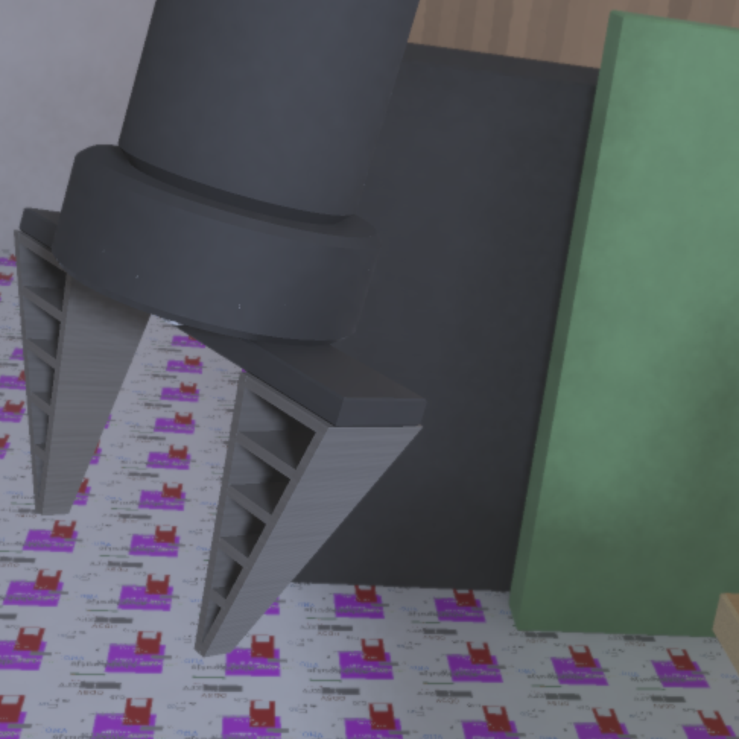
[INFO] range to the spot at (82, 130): 3958 mm
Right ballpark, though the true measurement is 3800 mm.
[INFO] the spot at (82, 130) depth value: 3800 mm
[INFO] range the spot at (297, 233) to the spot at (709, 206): 1736 mm
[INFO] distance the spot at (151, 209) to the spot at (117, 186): 9 mm
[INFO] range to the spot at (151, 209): 246 mm
